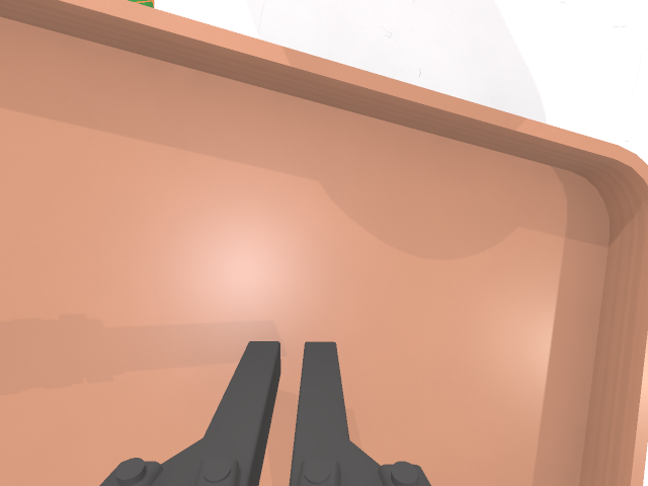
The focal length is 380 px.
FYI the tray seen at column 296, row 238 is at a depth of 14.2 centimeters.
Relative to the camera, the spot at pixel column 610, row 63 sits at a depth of 17.9 centimeters.
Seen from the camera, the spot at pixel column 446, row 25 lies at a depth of 16.2 centimeters.
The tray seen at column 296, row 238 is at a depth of 14.2 centimeters.
